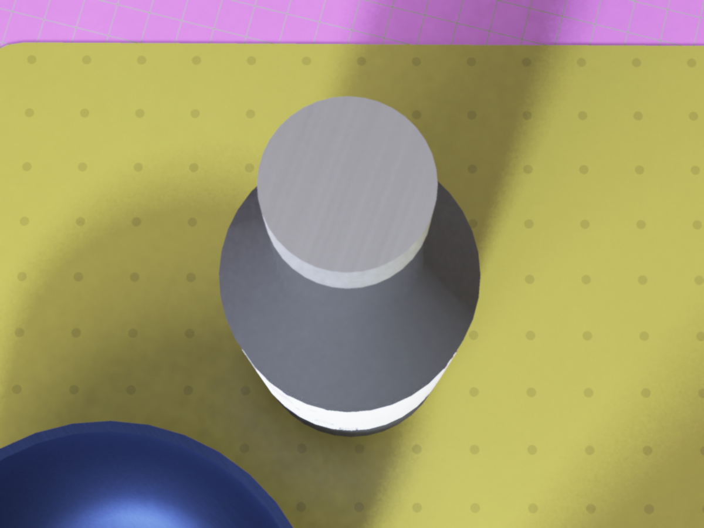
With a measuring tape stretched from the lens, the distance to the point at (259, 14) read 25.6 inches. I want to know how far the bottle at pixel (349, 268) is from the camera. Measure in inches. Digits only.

12.5

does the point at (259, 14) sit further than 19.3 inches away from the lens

yes

